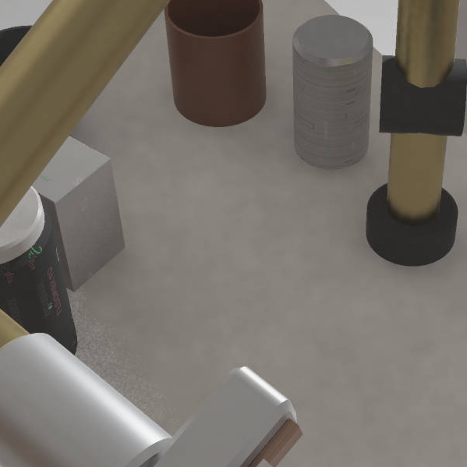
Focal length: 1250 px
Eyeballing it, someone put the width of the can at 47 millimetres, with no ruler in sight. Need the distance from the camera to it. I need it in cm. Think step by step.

Real size ~ 6.4 cm
Edge pixels: (293, 92), (370, 92)
Size in pixels = 370 - 293 = 77 px
Depth = focal length * real size / size in pixels = 1250 * 6.4 / 77 = 103.9 cm
